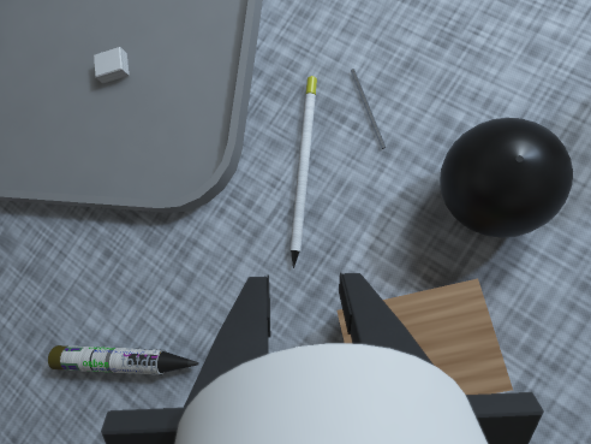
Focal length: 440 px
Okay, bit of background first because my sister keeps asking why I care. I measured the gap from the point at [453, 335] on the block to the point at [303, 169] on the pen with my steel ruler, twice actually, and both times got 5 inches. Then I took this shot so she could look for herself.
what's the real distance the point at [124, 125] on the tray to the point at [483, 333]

10 inches

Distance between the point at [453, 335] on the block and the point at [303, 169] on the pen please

Based on your figure, 5 inches.

